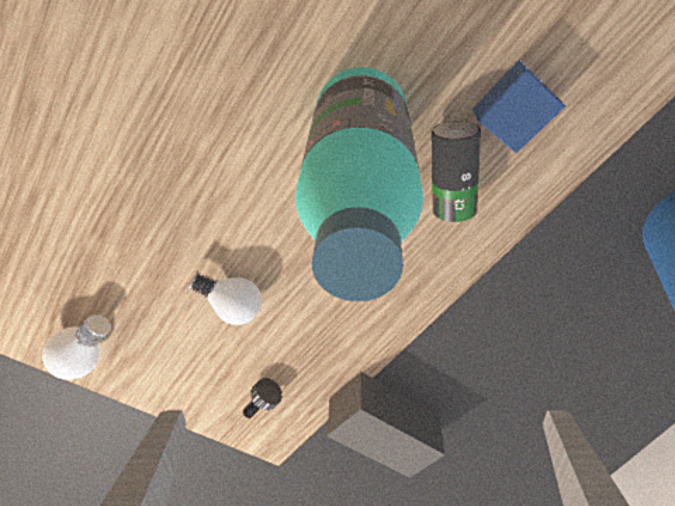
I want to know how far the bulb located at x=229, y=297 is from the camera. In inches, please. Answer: Around 13.1 in
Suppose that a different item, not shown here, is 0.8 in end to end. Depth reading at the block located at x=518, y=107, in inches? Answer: Around 10.3 in
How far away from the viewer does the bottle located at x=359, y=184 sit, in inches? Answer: Around 7.2 in
